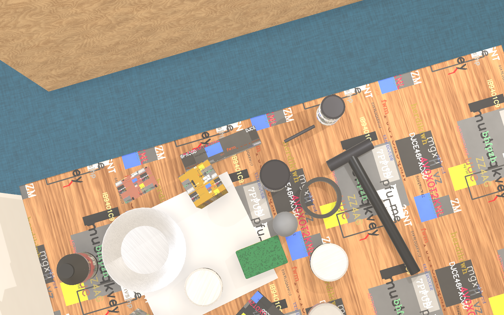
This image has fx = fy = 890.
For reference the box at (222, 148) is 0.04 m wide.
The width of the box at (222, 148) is 0.04 m.
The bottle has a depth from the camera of 1.71 m.
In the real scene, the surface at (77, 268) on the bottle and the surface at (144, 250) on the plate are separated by 0.19 m, point to point.
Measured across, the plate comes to 0.18 m.
